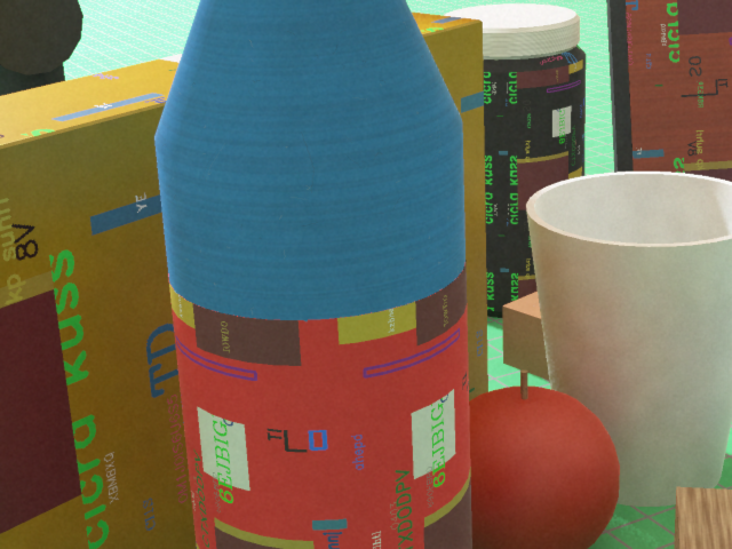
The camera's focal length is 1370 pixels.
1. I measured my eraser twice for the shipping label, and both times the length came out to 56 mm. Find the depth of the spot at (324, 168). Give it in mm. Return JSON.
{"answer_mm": 305}
